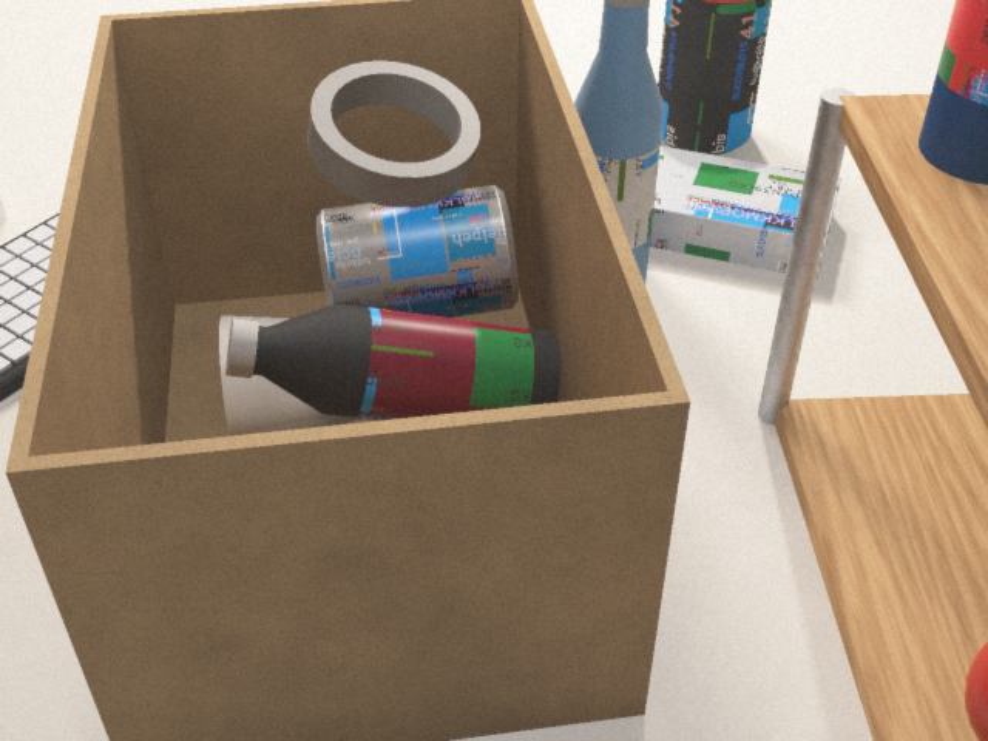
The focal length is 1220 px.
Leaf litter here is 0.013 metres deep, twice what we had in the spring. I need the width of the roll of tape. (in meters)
Approximately 0.096 metres
